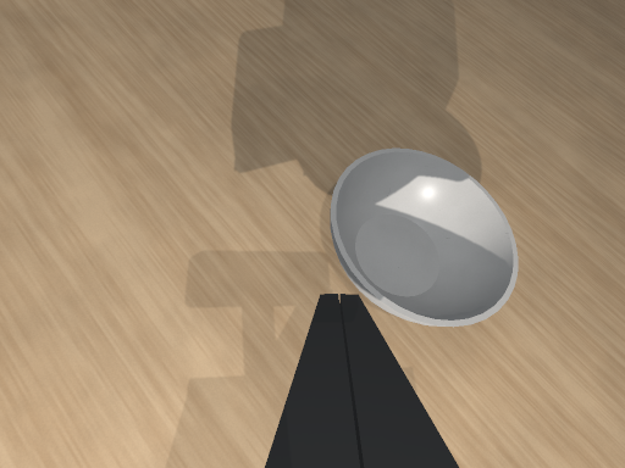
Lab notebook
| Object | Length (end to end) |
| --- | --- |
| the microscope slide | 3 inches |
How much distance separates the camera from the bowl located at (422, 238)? ~8.8 inches
